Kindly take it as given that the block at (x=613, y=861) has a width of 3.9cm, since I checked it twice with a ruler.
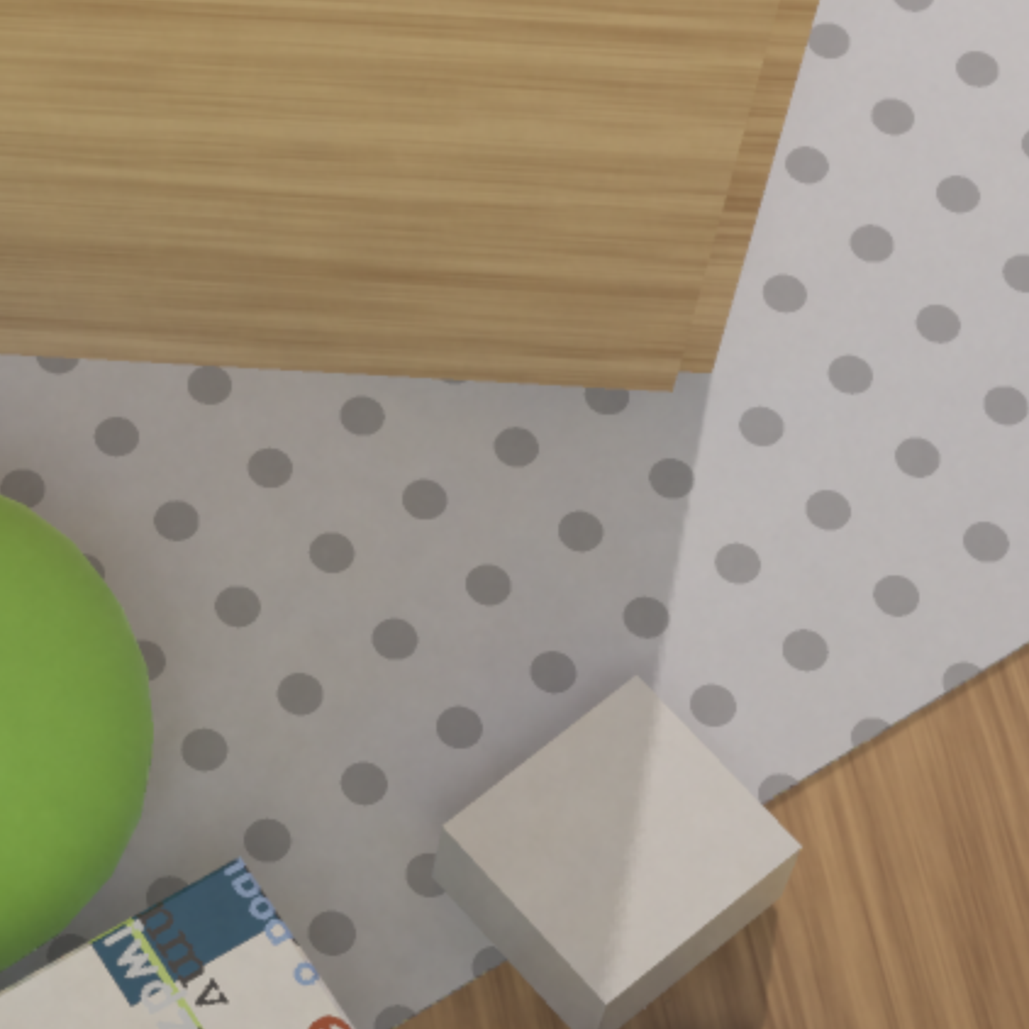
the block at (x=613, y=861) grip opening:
3.9cm.
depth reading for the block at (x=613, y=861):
56.8cm.
